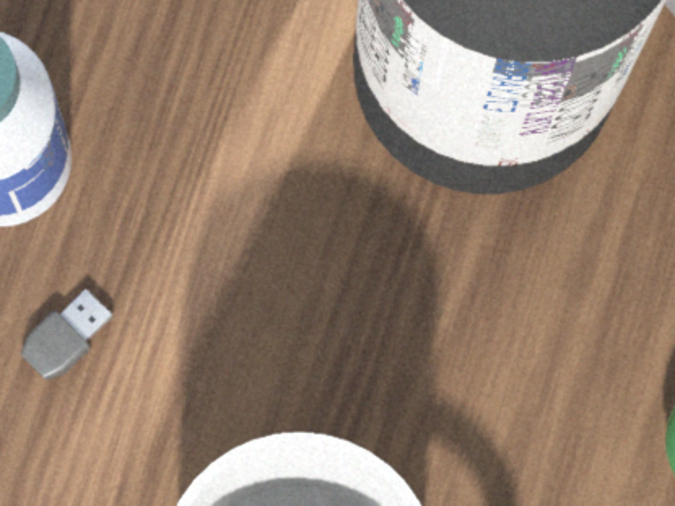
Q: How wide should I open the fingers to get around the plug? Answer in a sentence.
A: In reality, the plug is 0.7 in wide.
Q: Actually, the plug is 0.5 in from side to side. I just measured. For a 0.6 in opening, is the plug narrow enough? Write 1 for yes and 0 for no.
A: 1
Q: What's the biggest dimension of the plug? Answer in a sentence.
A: Along its longest axis, the plug measures 0.8 in.
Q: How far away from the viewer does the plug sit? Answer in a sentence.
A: The camera is separated from the plug by 23 in.
